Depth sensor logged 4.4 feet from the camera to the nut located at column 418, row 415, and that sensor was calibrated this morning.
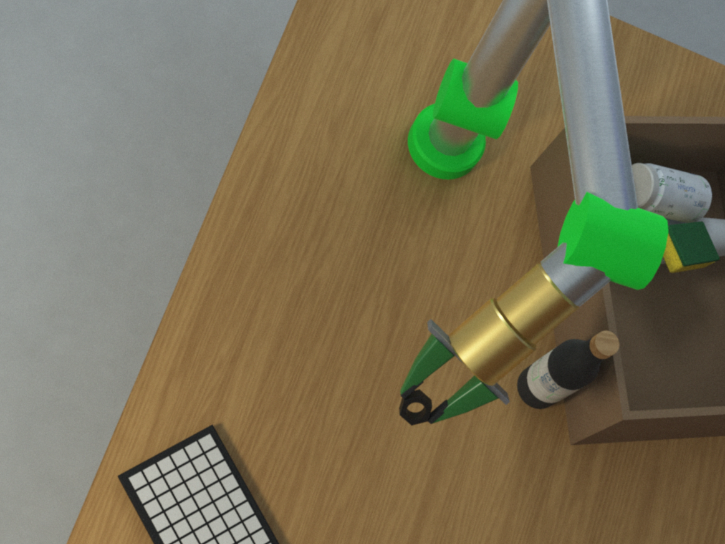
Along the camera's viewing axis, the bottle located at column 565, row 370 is 4.9 feet out.
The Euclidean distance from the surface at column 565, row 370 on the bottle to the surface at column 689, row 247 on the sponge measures 0.9 feet.
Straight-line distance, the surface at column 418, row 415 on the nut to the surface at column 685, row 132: 2 feet.
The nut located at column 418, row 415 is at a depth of 4.4 feet.
